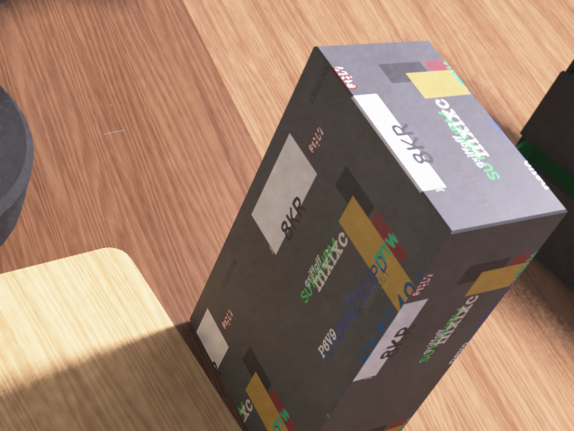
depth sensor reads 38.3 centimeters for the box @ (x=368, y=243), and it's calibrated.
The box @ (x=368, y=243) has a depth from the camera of 38.3 centimeters.
